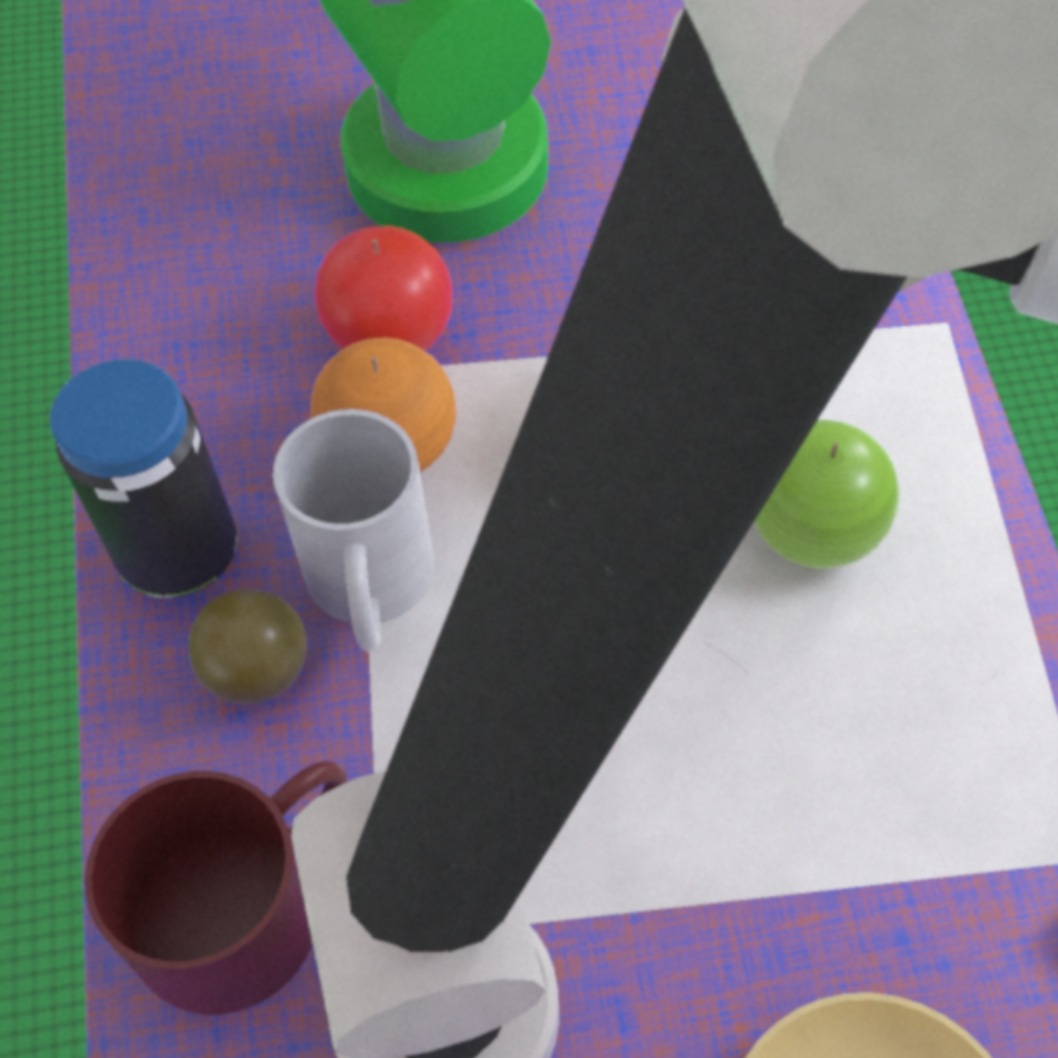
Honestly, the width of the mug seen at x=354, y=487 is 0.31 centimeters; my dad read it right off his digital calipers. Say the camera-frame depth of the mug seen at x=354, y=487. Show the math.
0.31 centimeters can't be right, so I'll go by the picture.
True size ≈ 6.5 cm
Edge pixels: (296, 548), (425, 507)
Size in pixels = √((425 − 296)² + (548 − 507)²) = 135 px
Focal length ≈ 1590 px
Distance = focal length × true size / size in pixels = 1590 × 6.5 / 135 = 76.6 cm
